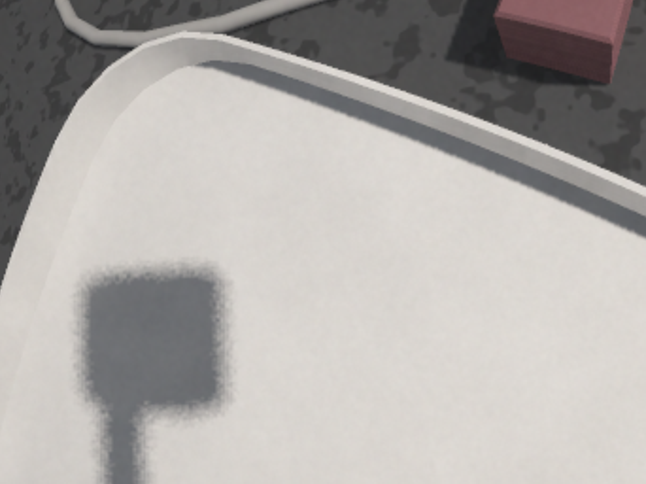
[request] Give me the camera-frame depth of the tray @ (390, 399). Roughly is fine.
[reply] 16 cm.
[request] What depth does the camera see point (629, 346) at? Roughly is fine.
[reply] 14 cm.
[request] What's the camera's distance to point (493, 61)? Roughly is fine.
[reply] 17 cm.
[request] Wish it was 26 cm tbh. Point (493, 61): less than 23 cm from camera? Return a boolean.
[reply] True
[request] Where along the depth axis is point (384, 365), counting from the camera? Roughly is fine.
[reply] 16 cm.
